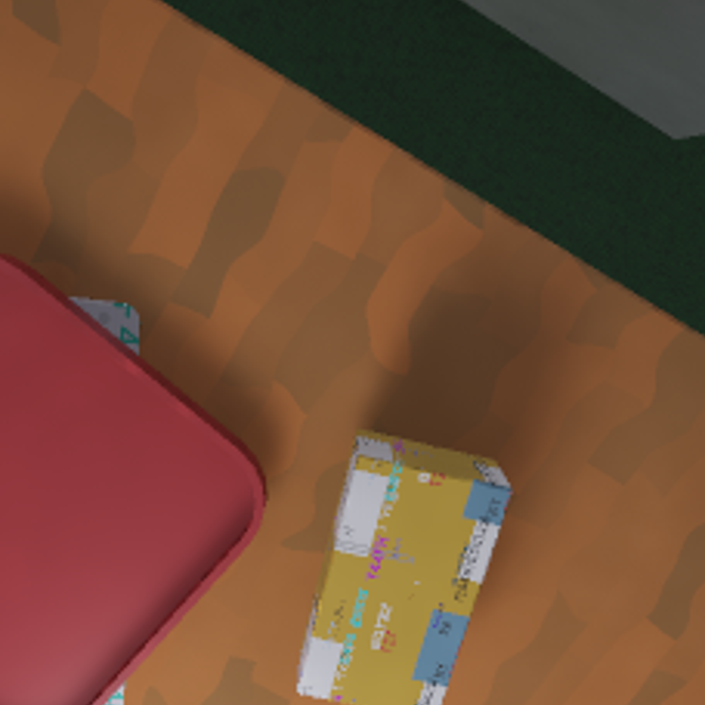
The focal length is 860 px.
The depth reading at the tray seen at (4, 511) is 16.2 in.
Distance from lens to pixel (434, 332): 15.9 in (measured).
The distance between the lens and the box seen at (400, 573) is 14.6 in.
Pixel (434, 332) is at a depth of 15.9 in.
